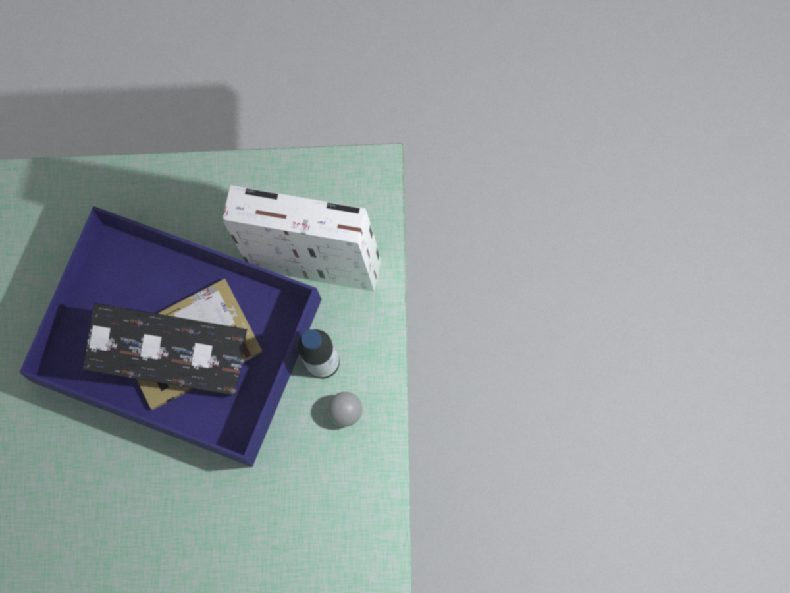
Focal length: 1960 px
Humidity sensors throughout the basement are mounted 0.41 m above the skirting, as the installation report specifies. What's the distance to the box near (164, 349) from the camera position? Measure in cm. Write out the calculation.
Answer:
Physical size ≈ 10.9 cm
Endpoints: (159, 382), (170, 315)
Apparent size = √((170 − 159)² + (382 − 315)²) = 68 px
Distance = focal length × physical size / apparent size = 1960 × 10.9 / 68 = 314.2 cm
